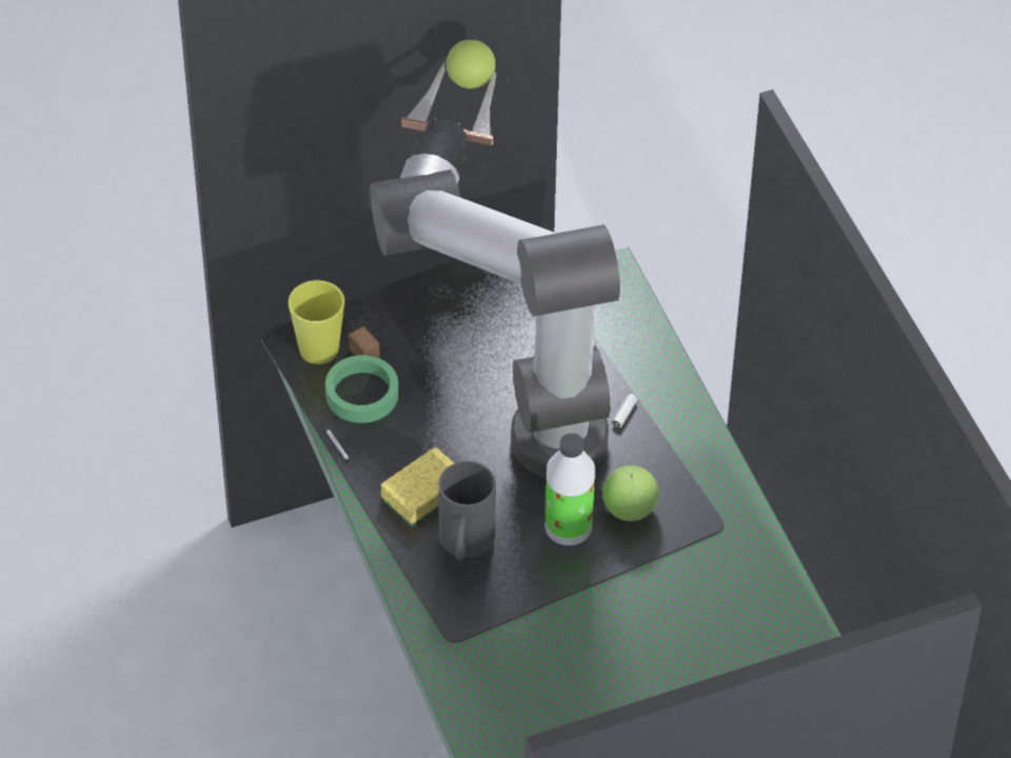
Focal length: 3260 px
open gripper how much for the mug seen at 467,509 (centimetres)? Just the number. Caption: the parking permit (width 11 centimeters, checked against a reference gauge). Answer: 7
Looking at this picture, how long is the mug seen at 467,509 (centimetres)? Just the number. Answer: 13
